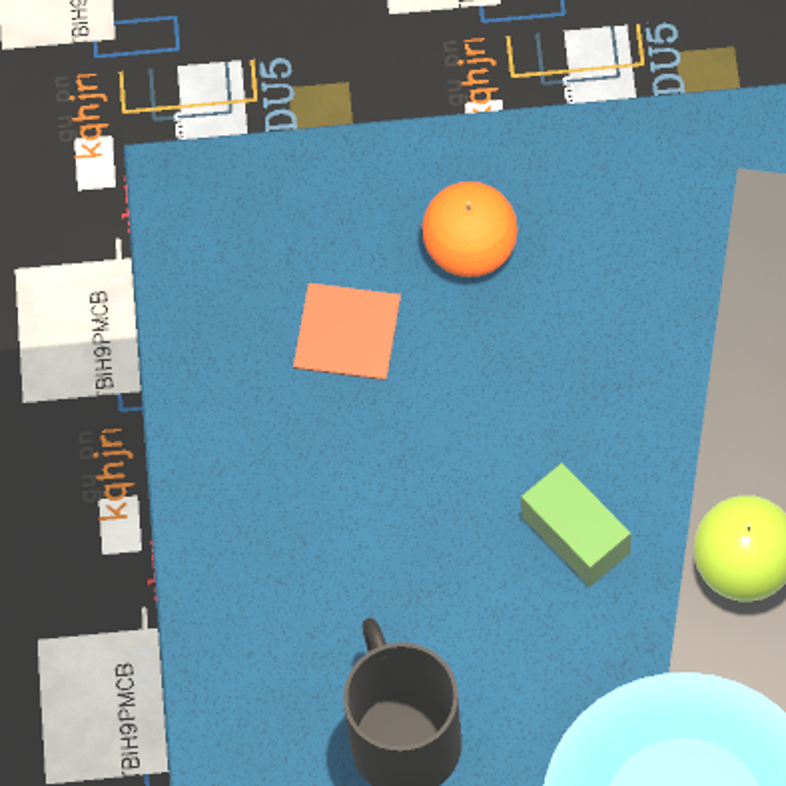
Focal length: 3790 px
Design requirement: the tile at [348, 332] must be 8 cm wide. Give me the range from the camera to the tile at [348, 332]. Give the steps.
Real span ≈ 6.6 cm
Endpoints: (302, 325), (391, 337)
Span in pixels = √((391 - 302)² + (337 - 325)²) = 90 px
Depth = focal length · real span / span in pixels = 3790 · 6.6 / 90 = 277.9 cm
